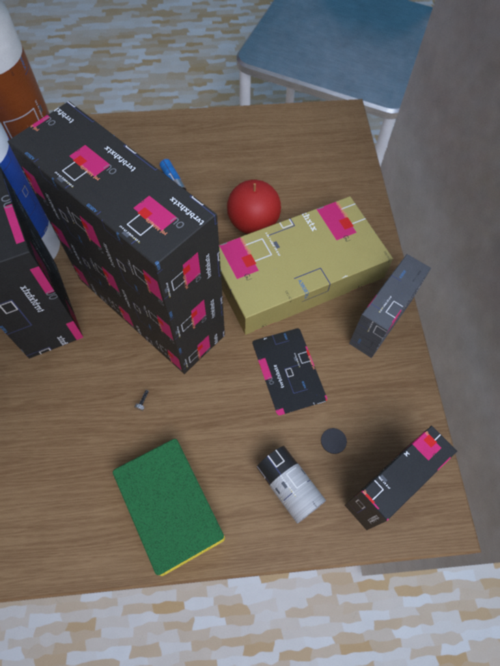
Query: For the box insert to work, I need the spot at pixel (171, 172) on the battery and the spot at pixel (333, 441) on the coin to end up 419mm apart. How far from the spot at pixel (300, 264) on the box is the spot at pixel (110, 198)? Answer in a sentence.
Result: A straight line from the spot at pixel (300, 264) on the box to the spot at pixel (110, 198) would be 233mm long.
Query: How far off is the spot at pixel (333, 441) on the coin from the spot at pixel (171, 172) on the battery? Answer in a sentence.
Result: In the real scene, the spot at pixel (171, 172) on the battery and the spot at pixel (333, 441) on the coin are separated by 370mm, point to point.
